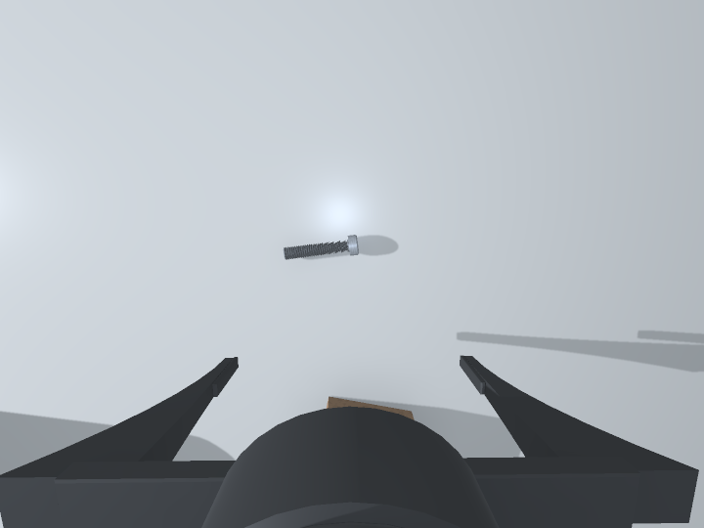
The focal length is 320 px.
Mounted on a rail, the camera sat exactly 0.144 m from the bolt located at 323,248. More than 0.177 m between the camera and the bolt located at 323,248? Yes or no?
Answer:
no
